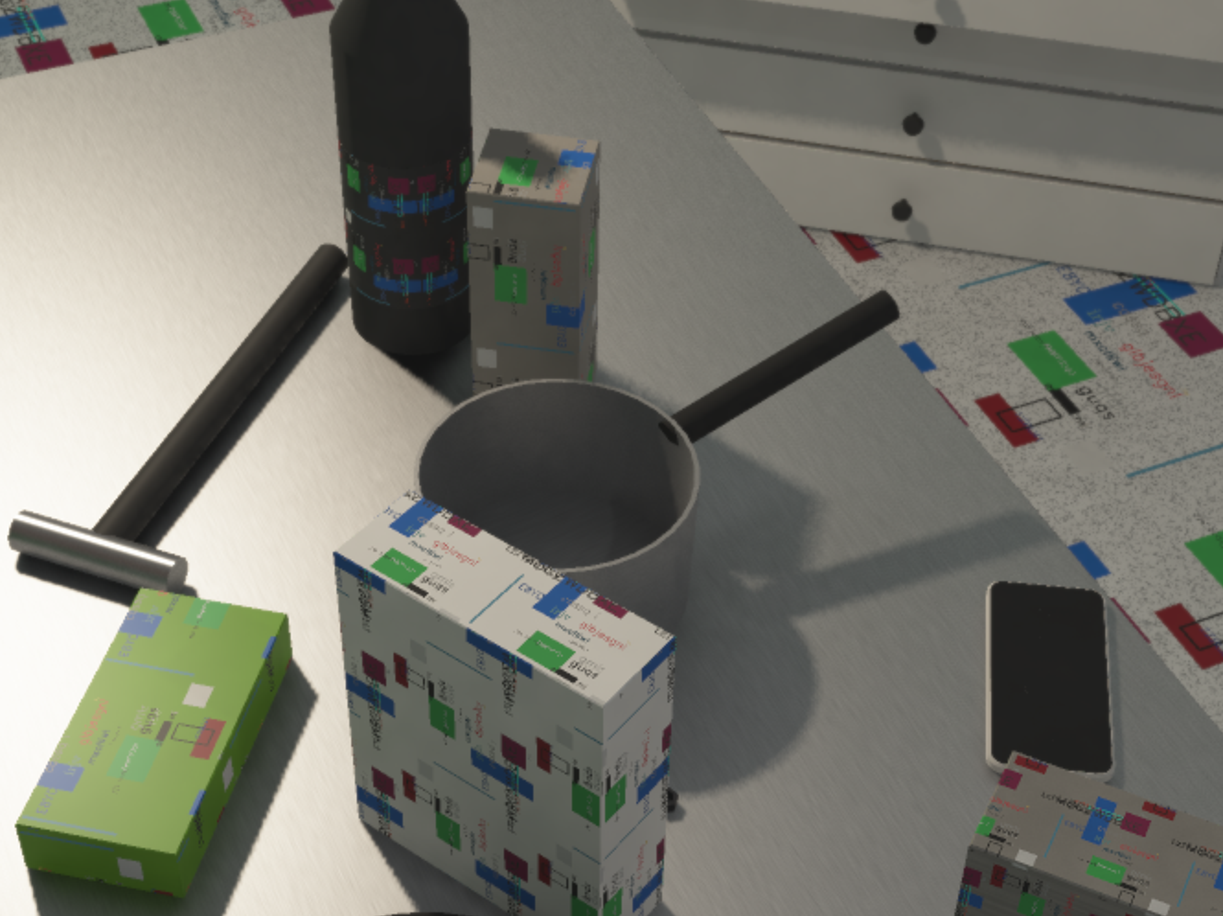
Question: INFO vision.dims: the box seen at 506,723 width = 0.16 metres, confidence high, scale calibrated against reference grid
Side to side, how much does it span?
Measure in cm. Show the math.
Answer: Actual span = 16.0 cm (from the question)
No estimate is needed, so the answer is 16.0 cm.
